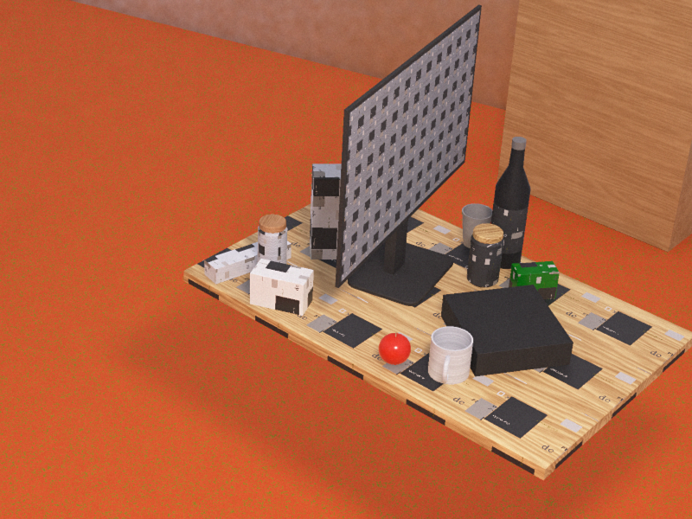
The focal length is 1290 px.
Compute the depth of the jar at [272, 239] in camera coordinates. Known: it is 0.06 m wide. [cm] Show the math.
Real size ≈ 6.0 cm (from the question)
Edges: (258, 239), (286, 239)
Size in the image = 286 - 258 = 28 px
Distance from the camera = focal length · real size / size in the image = 1290 · 6.0 / 28 = 276.4 cm
